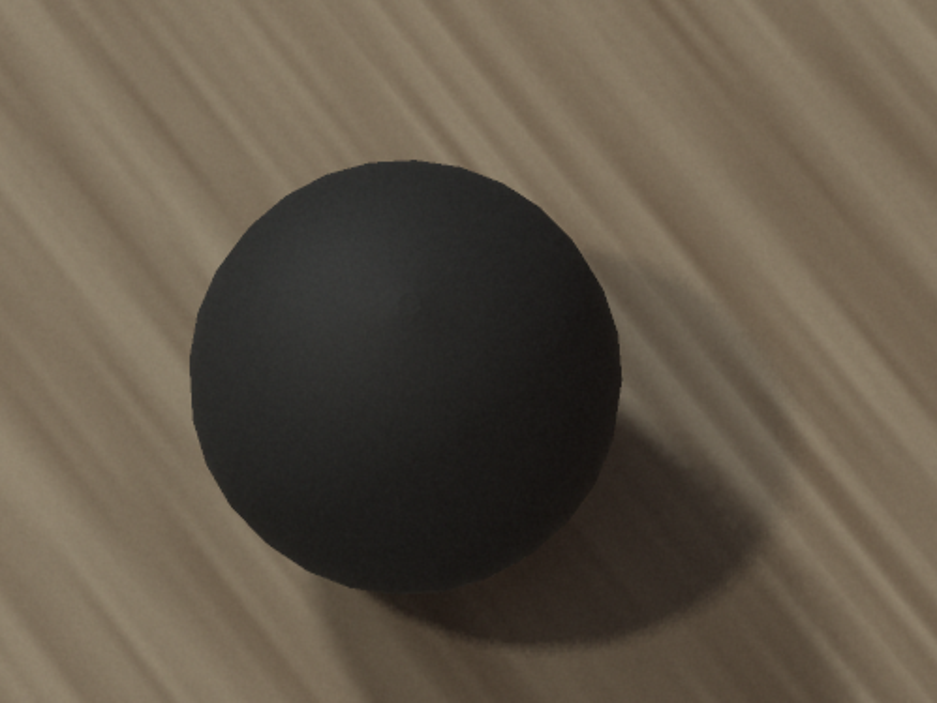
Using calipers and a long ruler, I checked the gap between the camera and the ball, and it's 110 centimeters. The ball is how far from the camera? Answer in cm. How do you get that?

Distance from the camera = 110.0 cm (given)
Answer: 110.0 cm
